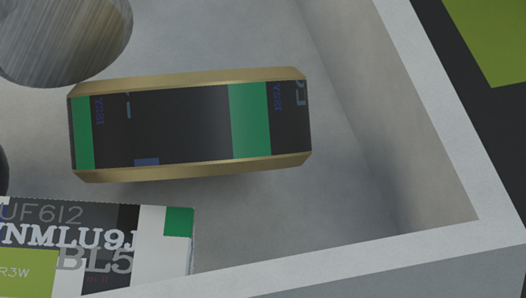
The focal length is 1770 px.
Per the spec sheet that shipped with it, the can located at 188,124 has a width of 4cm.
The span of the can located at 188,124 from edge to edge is 4cm.
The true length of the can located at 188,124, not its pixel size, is 10cm.
